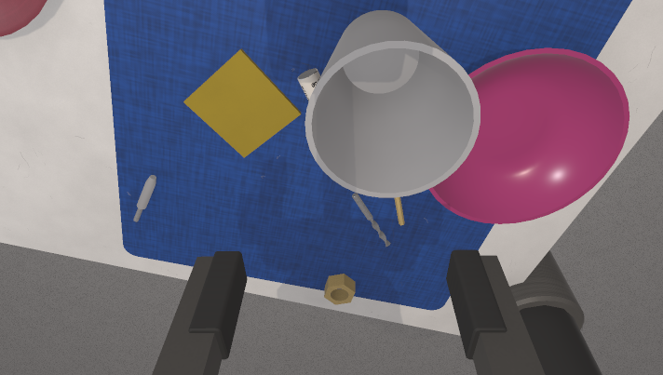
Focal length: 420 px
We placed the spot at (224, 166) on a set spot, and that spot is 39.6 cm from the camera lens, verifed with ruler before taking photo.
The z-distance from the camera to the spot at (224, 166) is 39.6 cm.
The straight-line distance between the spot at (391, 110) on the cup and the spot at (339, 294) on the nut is 24.6 cm.
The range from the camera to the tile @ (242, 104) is 35.5 cm.
